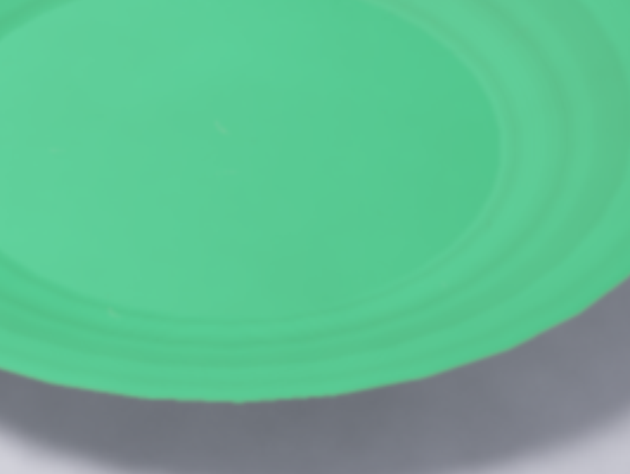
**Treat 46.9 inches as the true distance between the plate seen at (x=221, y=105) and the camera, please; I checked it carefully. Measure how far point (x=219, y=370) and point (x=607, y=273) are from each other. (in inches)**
It comes to 4.7 inches.

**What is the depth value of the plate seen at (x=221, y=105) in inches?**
According to the information above, 46.9 inches.

